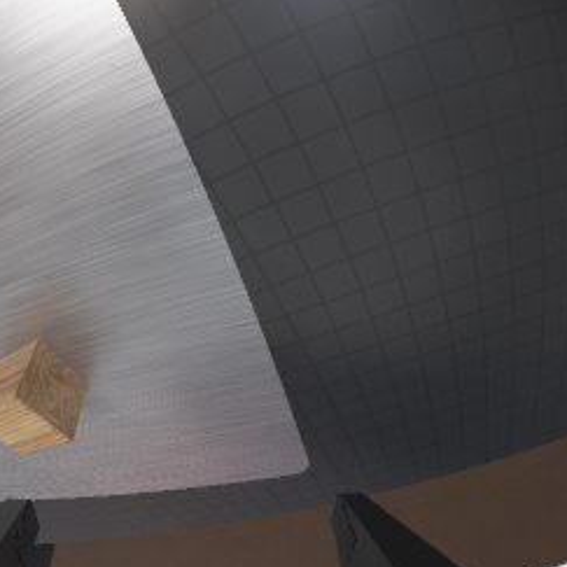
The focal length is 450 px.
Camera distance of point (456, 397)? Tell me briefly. About 23.8 cm from the camera.
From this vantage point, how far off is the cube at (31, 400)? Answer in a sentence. Its depth is about 17.1 cm.
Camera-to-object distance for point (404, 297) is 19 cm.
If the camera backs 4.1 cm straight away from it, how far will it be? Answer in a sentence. It works out to 23.1 cm.
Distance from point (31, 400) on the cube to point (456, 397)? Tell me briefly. Straight line: 21.6 cm.
